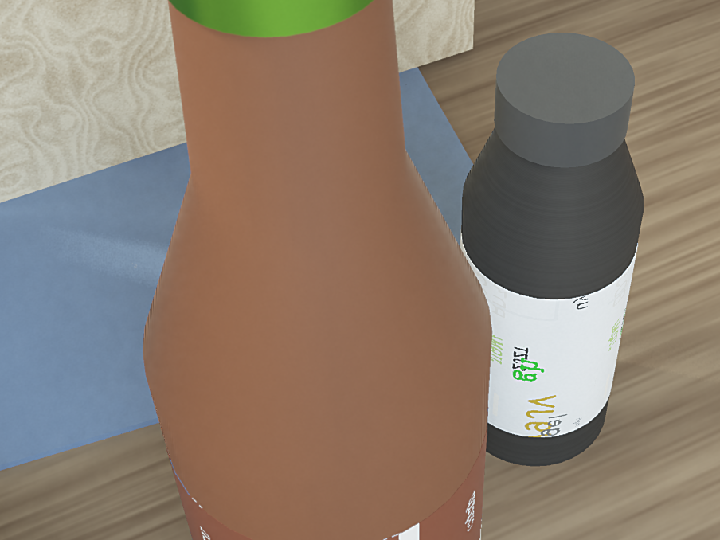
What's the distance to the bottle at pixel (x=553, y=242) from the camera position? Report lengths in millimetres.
about 291 mm

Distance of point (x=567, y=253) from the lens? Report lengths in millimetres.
about 293 mm

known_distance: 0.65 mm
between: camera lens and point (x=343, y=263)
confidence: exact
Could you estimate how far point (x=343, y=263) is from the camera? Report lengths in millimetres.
Roughly 183 mm. The 0.65 mm figure must have the wrong number or unit.

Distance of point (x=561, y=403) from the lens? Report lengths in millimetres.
about 337 mm

